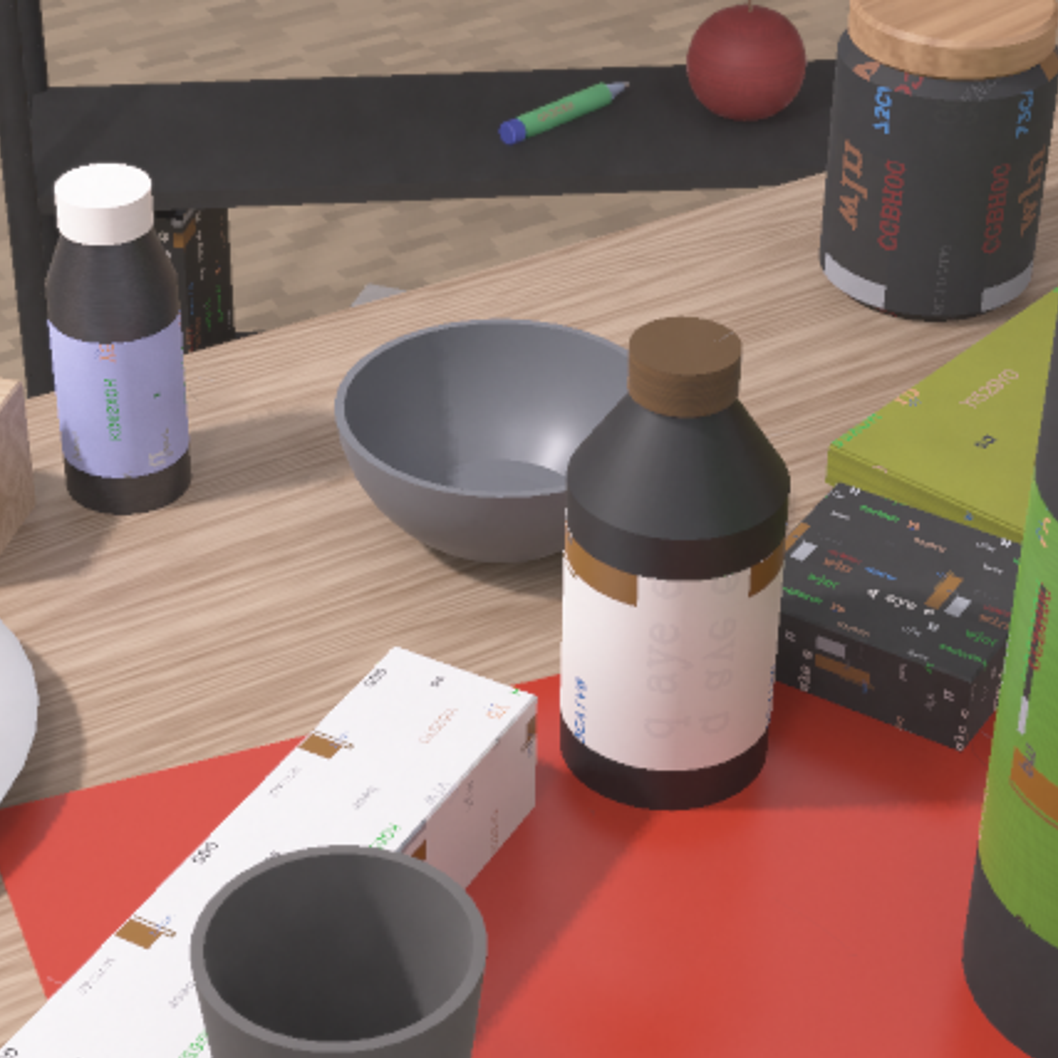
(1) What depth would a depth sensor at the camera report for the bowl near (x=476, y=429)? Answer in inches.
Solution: 35.9
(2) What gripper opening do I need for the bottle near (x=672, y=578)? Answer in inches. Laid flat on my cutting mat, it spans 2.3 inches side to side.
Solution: 2.3
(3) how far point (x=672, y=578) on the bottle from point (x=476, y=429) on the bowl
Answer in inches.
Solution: 8
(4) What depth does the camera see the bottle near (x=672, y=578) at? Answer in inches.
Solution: 28.1
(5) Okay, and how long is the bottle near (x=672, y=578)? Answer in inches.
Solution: 5.6
